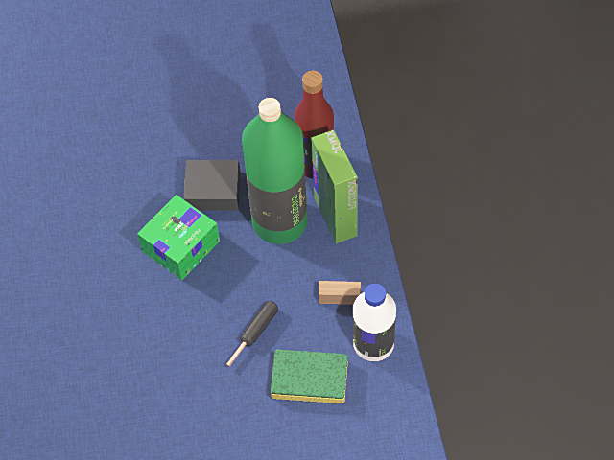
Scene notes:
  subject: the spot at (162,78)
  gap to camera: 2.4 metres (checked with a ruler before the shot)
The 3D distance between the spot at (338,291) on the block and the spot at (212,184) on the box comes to 0.27 metres.
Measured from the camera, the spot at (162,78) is 2.4 metres away.
